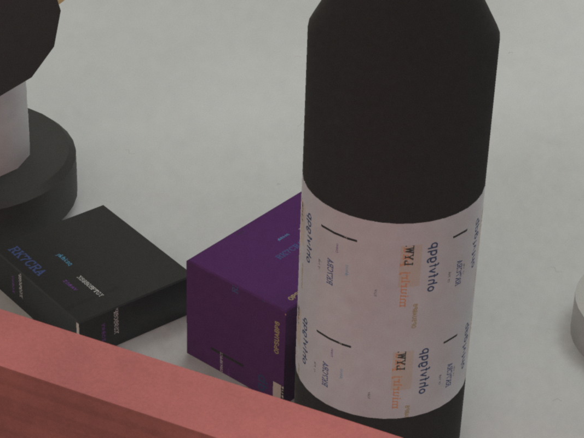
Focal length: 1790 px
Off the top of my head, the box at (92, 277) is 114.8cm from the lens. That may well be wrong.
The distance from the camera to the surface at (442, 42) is 78.4cm.
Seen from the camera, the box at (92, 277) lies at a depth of 100.5cm.
